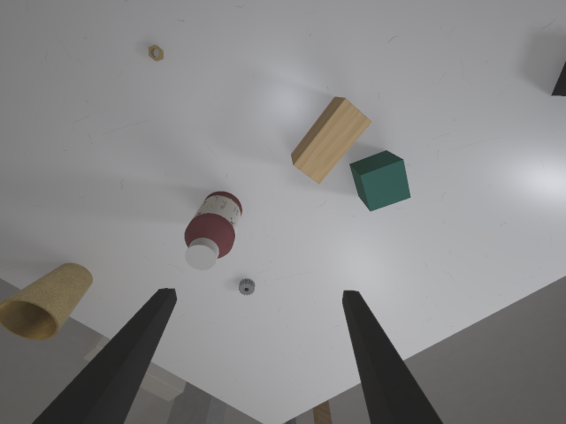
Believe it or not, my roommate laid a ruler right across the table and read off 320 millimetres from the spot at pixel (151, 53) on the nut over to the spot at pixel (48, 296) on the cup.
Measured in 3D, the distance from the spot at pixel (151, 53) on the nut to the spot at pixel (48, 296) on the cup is 320 millimetres.
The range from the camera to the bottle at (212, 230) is 265 millimetres.
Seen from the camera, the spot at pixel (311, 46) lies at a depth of 273 millimetres.
